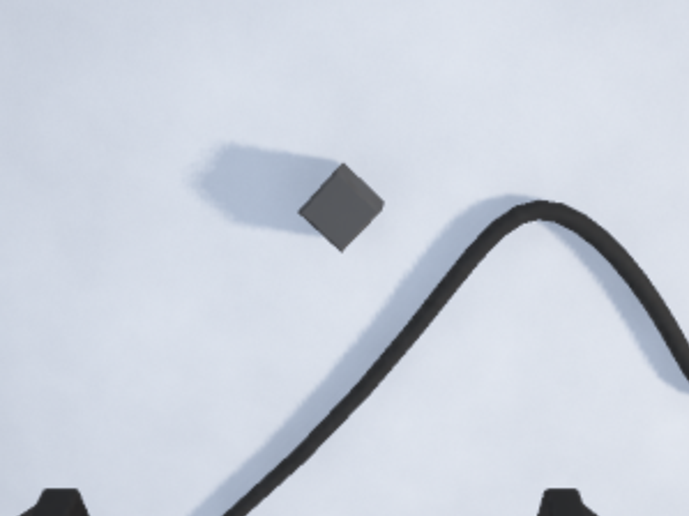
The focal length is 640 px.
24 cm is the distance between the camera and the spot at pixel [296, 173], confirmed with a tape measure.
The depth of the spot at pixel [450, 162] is 23.2 cm.
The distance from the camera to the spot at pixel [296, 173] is 24 cm.
